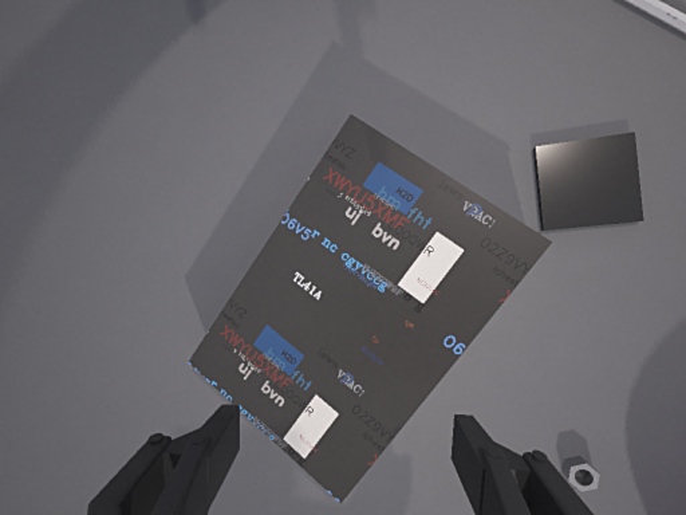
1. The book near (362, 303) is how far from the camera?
about 0.21 m
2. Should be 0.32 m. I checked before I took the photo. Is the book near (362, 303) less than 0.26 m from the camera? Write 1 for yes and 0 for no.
0
